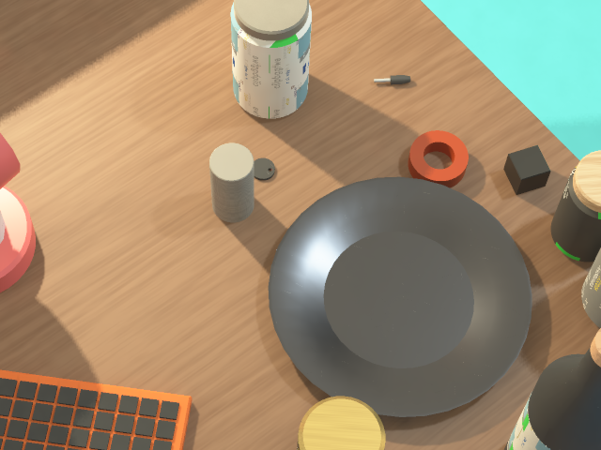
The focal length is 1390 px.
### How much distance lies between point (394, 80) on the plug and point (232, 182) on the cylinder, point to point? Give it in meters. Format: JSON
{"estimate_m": 0.25}

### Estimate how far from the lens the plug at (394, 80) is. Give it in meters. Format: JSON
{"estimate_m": 1.45}

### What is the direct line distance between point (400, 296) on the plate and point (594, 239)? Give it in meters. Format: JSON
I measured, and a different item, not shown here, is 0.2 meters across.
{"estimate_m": 0.19}

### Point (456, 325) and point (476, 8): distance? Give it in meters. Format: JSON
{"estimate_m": 1.16}

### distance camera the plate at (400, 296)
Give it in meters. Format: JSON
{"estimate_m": 1.34}

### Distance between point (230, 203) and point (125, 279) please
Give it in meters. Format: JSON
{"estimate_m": 0.13}

